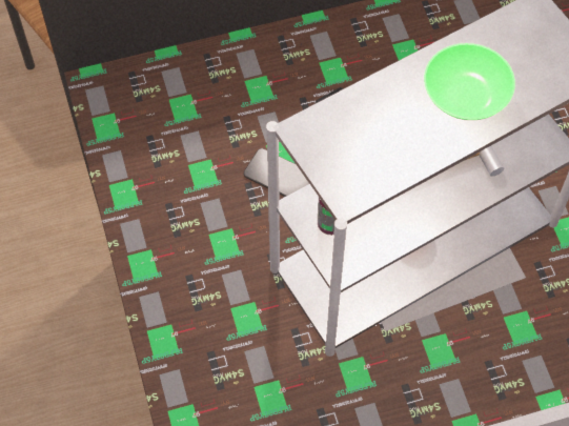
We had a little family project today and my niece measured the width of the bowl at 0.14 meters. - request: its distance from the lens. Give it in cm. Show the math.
True size = 14.0 cm (from the question)
Endpoints: (424, 82), (514, 82)
Size in pixels = 514 − 424 = 90 px
Focal length ≈ 1240 px
Distance from the camera = focal length × true size ÷ size in pixels = 1240 × 14.0 ÷ 90 = 192.9 cm
